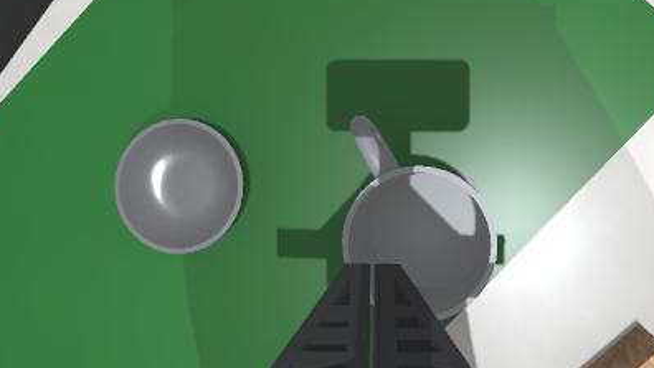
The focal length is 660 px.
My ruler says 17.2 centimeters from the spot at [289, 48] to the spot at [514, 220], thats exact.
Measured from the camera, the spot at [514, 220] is 38.5 centimeters away.
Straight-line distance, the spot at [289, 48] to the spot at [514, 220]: 17.2 centimeters.
